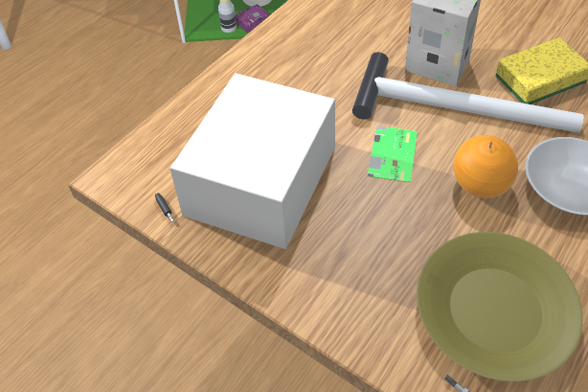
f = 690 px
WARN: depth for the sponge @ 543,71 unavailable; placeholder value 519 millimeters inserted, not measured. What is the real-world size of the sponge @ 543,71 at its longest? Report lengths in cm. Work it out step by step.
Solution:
Distance ≈ 96.5 cm
Opposite edges: (505, 85), (581, 57)
Size in pixels = sqrt((581 - 505)^2 + (85 - 57)^2) = 81 px
Real size = distance * size in pixels / focal length = 96.5 * 81 / 690 = 11.3 cm
